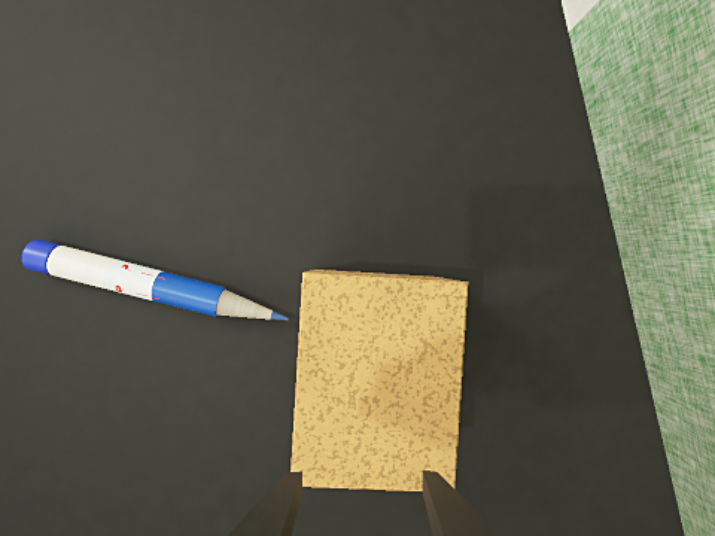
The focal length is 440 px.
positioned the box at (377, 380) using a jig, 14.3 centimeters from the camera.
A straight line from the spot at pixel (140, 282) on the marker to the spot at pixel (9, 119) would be 9.5 centimeters long.
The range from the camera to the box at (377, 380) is 14.3 centimeters.
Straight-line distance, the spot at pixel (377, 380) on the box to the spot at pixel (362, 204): 8.5 centimeters.
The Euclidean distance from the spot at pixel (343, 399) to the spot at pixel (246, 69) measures 14.9 centimeters.
